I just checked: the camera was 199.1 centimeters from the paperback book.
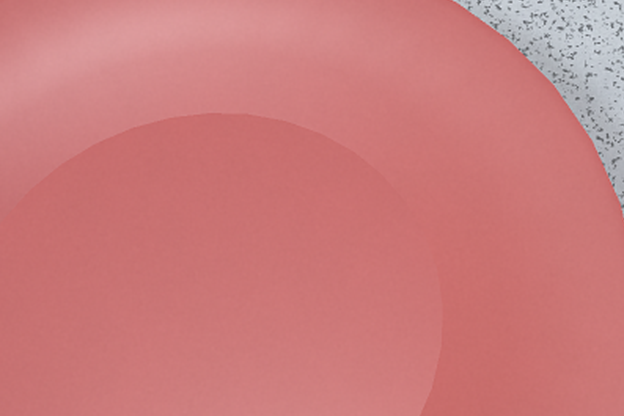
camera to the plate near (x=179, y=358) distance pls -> ~25.1 centimeters
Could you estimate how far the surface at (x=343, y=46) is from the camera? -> ~27.6 centimeters
